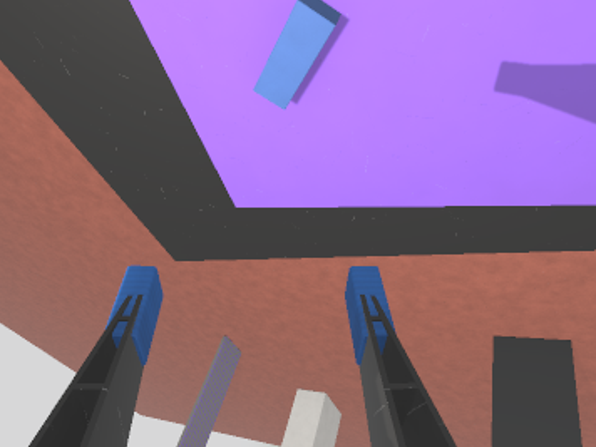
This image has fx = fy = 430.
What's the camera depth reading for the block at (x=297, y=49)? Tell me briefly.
The depth of the block at (x=297, y=49) is 36.1 cm.
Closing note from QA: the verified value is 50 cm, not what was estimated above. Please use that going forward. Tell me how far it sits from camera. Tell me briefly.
The camera sees the block at (x=297, y=49) at a depth of 50 cm.
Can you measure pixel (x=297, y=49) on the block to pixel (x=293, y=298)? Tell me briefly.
The segment joining pixel (x=297, y=49) on the block and pixel (x=293, y=298) has a length of 266.3 cm.
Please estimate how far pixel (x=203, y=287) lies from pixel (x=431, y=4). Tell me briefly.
Between pixel (x=203, y=287) and pixel (x=431, y=4), the distance is 306.8 cm.
